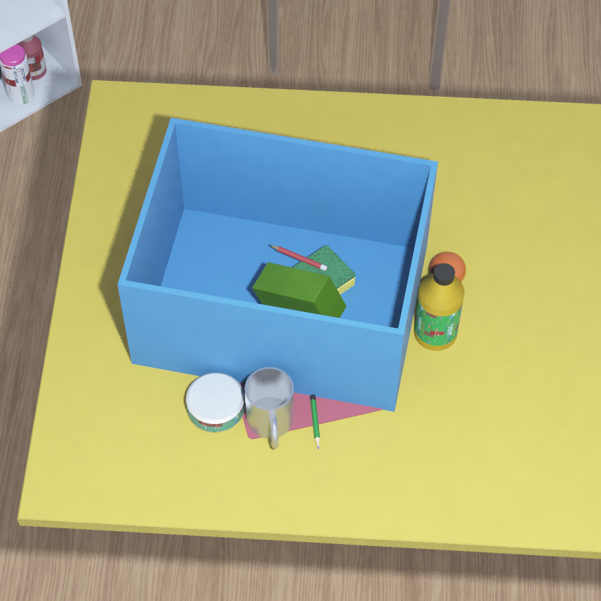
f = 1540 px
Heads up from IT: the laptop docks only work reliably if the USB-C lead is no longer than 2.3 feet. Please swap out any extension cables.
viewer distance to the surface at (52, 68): 11.9 feet
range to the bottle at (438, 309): 7.3 feet
